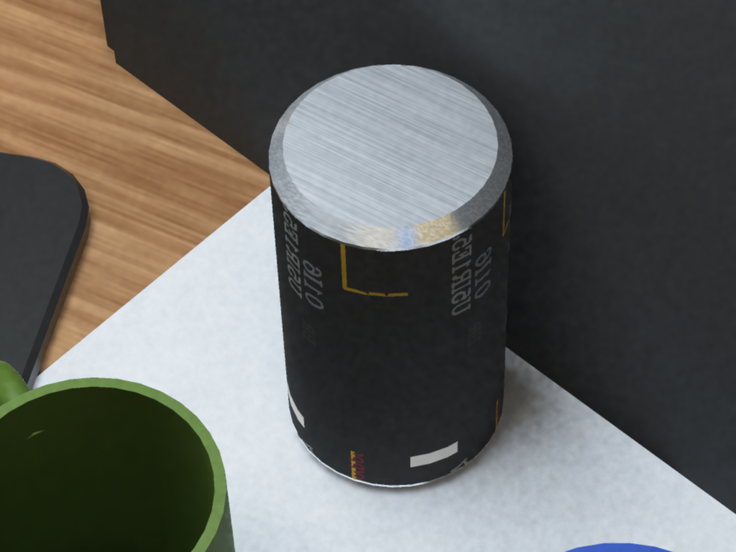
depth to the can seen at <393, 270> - 63 centimetres
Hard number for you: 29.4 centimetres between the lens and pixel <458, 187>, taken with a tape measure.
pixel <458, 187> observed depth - 29.4 centimetres
